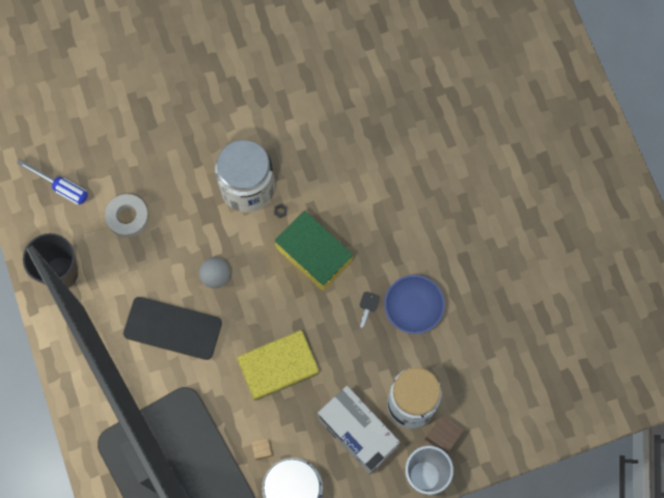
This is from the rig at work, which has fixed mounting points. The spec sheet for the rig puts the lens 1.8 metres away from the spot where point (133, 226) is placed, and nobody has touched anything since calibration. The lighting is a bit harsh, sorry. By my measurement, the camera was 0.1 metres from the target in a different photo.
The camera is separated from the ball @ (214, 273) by 1.75 metres.
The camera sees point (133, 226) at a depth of 1.8 metres.
